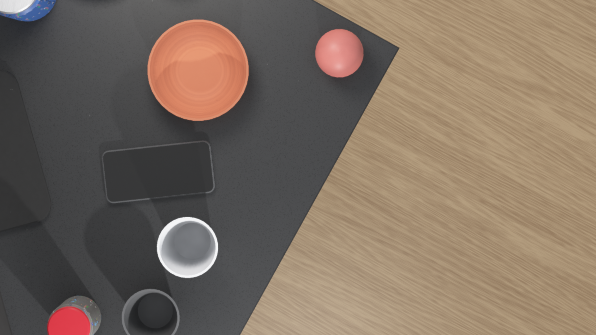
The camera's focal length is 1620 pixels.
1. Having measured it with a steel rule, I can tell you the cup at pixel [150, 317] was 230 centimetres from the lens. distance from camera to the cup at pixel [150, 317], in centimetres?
230
